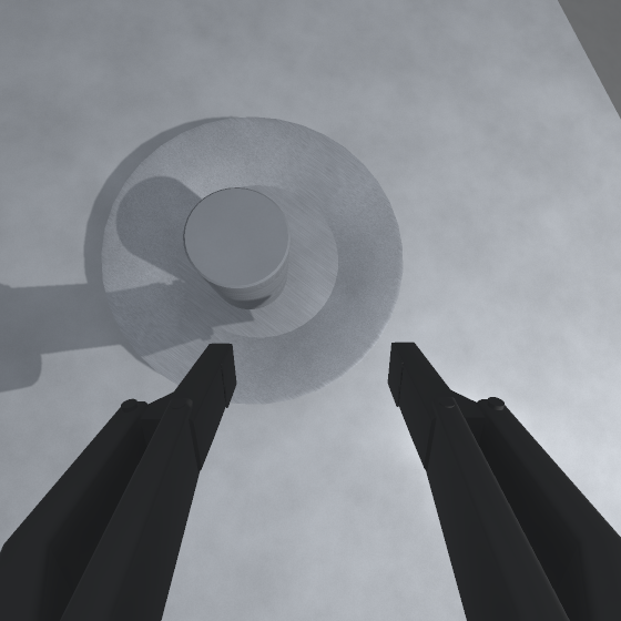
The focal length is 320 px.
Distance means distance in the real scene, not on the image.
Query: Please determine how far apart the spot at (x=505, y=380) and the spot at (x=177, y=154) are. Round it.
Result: About 30 centimetres.
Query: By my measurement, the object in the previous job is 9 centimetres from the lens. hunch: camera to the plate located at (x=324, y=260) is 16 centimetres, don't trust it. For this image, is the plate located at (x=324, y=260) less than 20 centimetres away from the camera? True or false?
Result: False.
